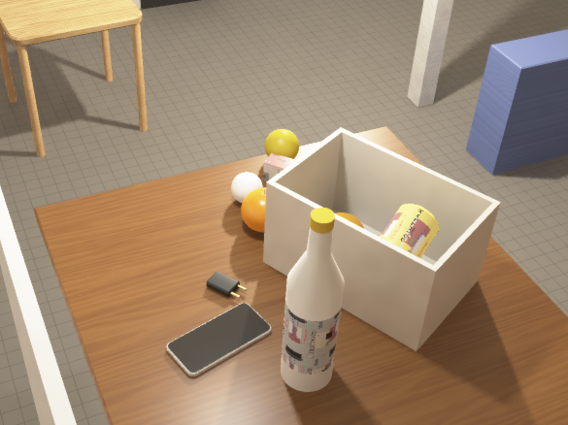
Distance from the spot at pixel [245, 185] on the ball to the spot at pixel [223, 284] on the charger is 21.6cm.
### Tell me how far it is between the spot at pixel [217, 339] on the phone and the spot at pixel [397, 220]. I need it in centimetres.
I get 32.6 cm.

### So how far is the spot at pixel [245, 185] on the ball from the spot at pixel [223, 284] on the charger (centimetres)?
It's 21.6 cm, as stated.

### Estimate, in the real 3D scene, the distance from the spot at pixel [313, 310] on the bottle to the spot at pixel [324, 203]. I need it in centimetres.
41.3 cm

